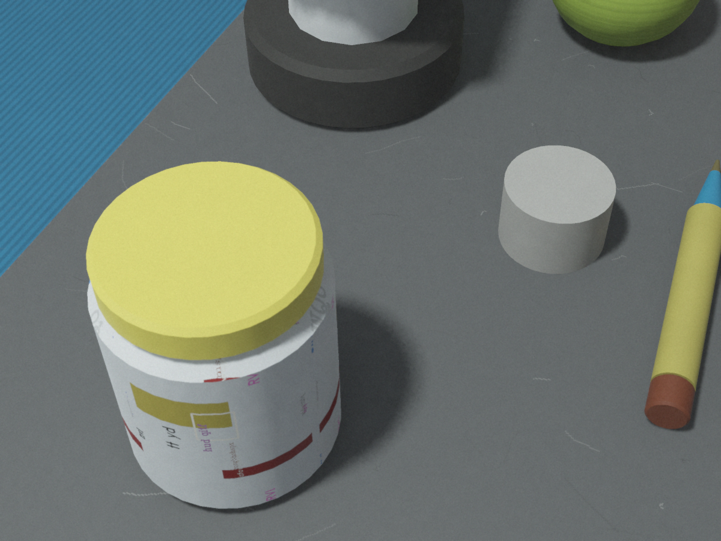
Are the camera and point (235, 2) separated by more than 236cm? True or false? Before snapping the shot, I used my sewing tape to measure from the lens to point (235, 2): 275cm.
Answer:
True
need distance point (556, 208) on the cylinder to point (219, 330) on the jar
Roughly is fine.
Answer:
23cm
